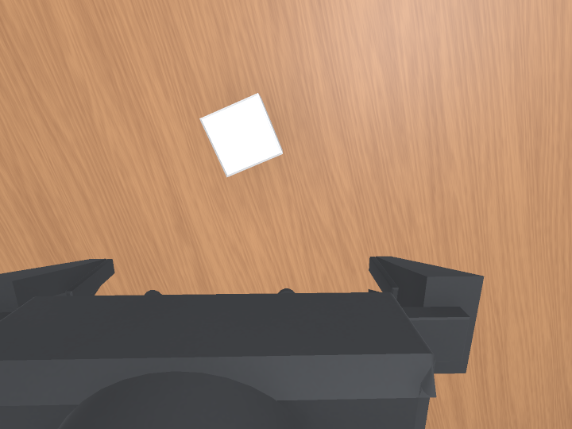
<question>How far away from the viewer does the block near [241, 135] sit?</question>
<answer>15cm</answer>
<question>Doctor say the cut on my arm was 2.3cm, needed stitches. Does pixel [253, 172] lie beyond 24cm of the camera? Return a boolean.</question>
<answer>False</answer>
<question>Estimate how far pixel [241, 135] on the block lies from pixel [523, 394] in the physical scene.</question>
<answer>27.5cm</answer>
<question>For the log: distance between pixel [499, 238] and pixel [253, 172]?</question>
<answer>16cm</answer>
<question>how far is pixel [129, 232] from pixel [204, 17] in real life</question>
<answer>12.9cm</answer>
